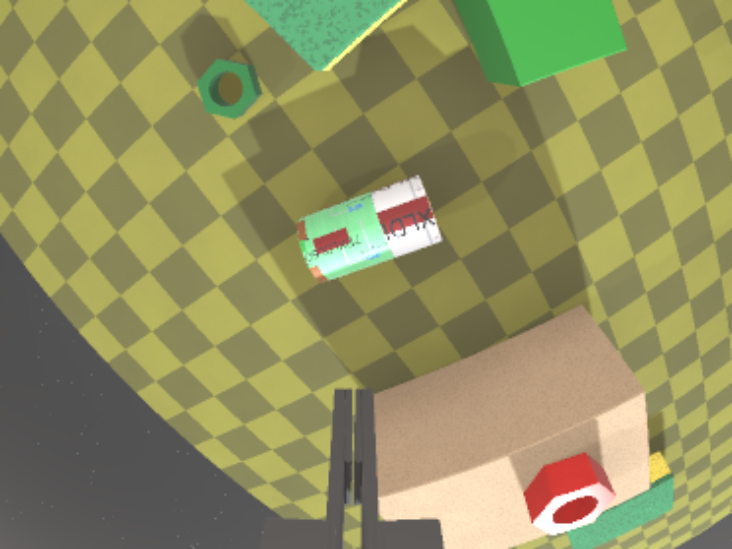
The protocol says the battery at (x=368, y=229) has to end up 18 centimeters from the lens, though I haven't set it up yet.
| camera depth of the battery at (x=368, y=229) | 19.4 centimeters |
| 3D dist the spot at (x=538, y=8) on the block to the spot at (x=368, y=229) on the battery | 11.5 centimeters |
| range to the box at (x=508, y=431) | 20 centimeters |
